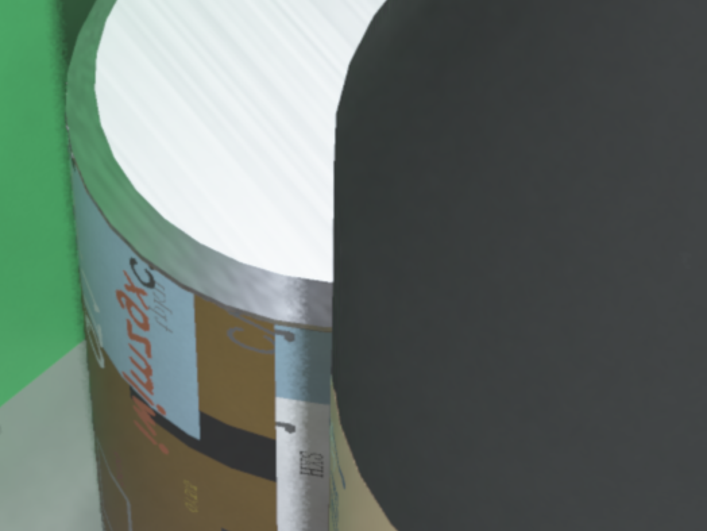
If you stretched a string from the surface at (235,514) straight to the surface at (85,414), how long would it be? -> About 8.3 centimeters.
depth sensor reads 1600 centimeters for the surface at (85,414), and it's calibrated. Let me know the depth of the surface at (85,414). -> That 1600 centimeters doesn't fit this picture. I'd estimate 55 centimeters.
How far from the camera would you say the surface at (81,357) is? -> About 55.6 centimeters.
